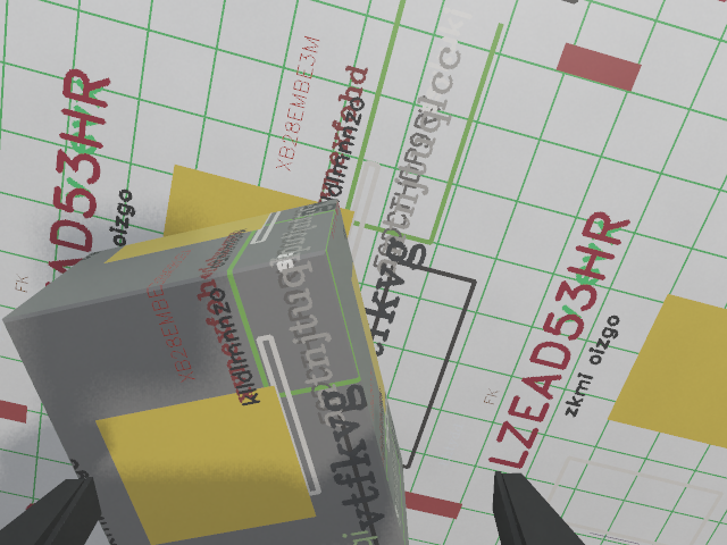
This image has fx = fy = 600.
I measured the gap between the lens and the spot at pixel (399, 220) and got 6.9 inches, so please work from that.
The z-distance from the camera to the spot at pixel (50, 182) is 6.8 inches.
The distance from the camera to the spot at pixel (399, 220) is 6.9 inches.
